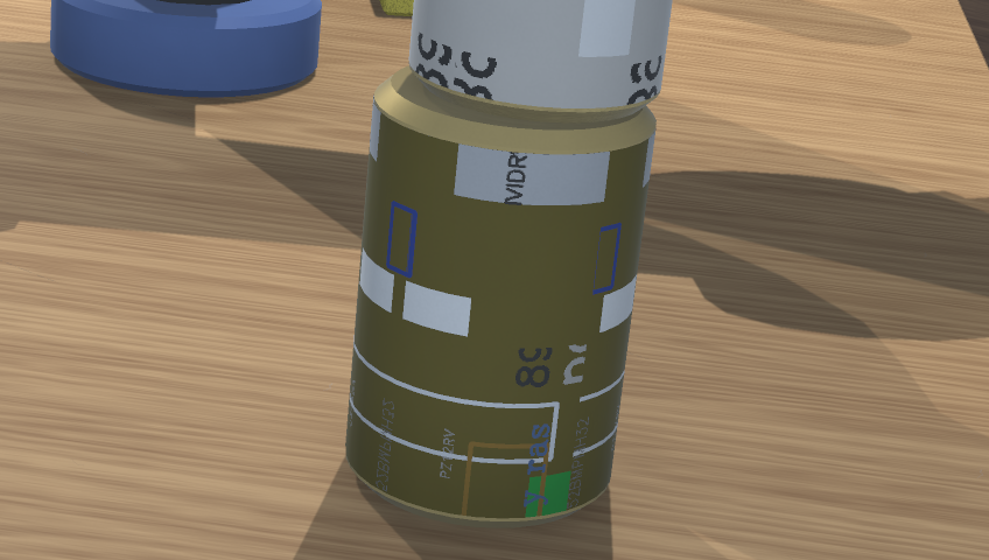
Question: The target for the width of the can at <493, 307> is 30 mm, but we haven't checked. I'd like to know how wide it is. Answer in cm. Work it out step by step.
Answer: Distance from the camera: about 56.4 cm
Edges: (358, 285), (630, 320)
Size in the image = sqrt((630 - 358)^2 + (320 - 285)^2) = 274 px
Focal length: about 2140 px
Real size = distance from the camera * size in the image / focal length = 56.4 * 274 / 2140 = 7.2 cm
